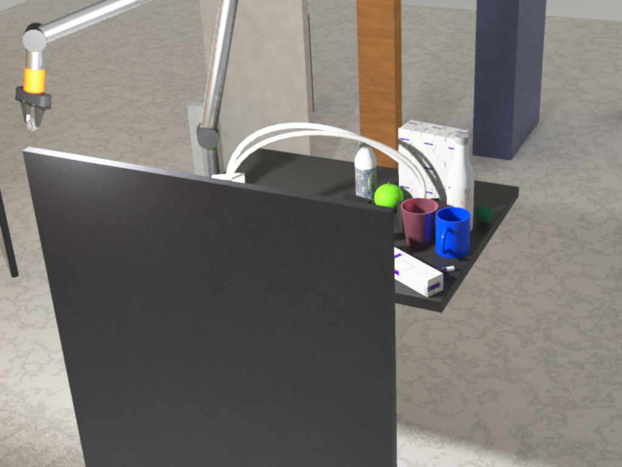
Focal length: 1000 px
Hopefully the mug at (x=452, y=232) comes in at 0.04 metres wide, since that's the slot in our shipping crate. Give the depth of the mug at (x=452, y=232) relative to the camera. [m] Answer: roughly 2.18 metres
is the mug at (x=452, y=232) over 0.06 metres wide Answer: yes
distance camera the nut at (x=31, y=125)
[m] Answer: roughly 2.33 metres
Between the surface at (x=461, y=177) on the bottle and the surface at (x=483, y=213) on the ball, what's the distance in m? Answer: roughly 0.13 metres
